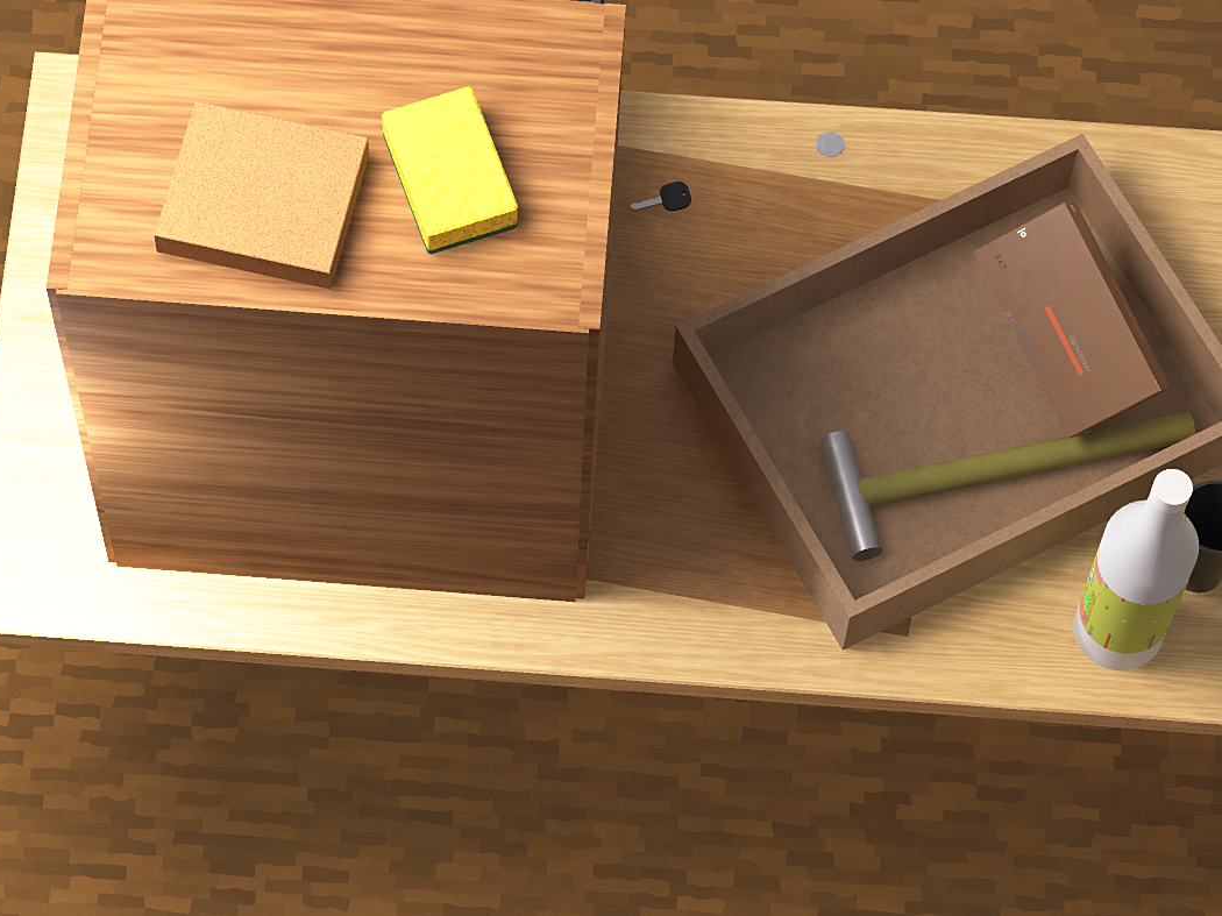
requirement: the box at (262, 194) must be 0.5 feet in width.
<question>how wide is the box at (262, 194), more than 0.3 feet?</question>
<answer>yes</answer>
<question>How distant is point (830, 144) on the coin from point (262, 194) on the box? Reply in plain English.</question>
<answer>From point (262, 194) on the box to point (830, 144) on the coin it is 2.6 feet.</answer>
